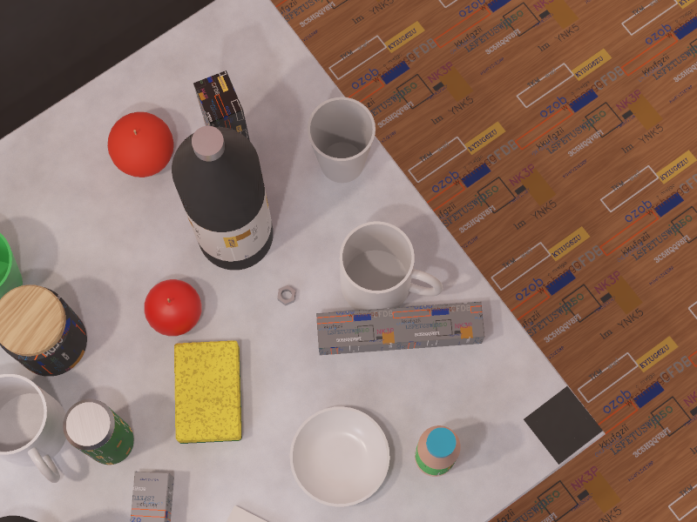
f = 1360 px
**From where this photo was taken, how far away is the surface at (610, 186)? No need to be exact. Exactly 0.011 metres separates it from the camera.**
That 0.011 metres doesn't fit this picture. I'd estimate 2.3 metres.

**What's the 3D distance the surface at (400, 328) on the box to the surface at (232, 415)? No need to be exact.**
About 0.2 metres.

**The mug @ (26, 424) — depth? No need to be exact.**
About 1.5 metres.

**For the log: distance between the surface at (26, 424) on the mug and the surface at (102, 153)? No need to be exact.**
About 0.3 metres.

